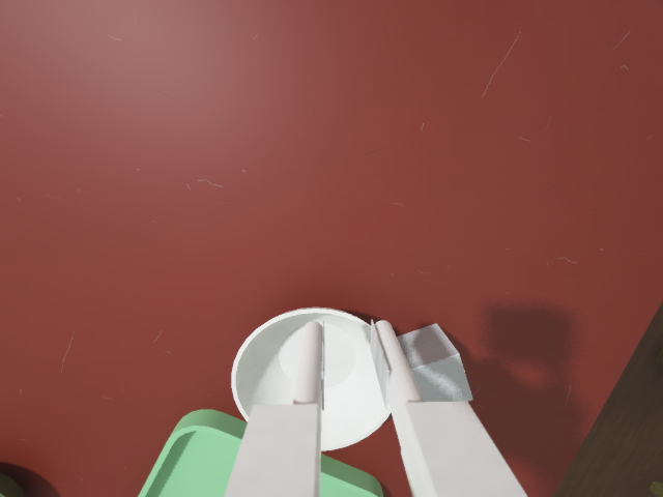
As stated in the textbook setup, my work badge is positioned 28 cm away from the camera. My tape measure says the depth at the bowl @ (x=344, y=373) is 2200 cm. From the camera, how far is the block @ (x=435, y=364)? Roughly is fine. 19 cm
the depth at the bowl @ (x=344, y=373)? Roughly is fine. About 23 cm, going by the photo. Is 2200 cm a typo?
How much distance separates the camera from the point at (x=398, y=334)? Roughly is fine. 22 cm
